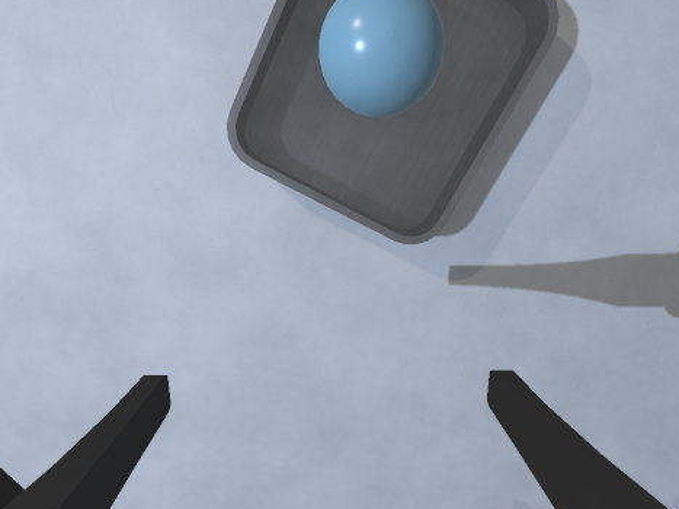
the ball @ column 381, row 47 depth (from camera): 15.7 cm
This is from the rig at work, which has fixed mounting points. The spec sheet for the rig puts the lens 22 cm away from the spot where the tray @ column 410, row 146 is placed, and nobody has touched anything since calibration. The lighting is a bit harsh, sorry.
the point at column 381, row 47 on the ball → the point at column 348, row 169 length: 7.5 cm
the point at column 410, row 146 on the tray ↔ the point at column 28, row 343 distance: 26.4 cm
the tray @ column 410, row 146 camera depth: 22 cm
